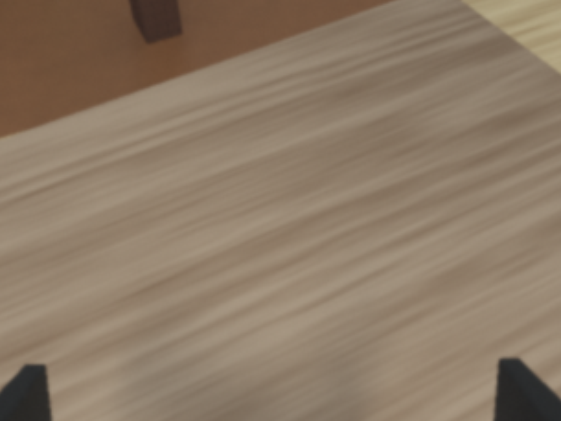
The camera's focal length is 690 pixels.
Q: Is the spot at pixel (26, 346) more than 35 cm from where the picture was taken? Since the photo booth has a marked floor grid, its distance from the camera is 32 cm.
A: No
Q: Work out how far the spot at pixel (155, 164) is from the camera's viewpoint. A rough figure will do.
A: 40 cm from the camera.
